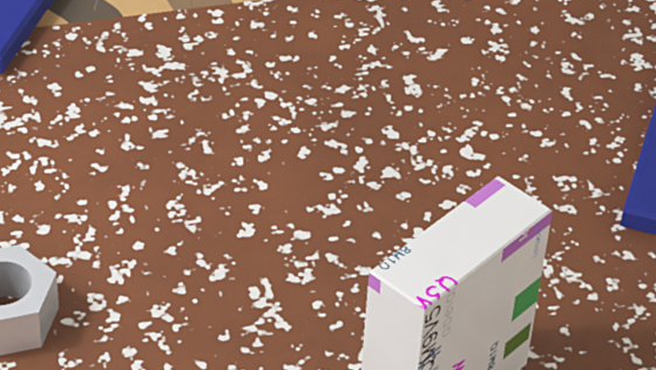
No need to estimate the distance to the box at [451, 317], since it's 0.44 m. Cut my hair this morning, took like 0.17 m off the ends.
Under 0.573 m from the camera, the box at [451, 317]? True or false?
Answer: True.
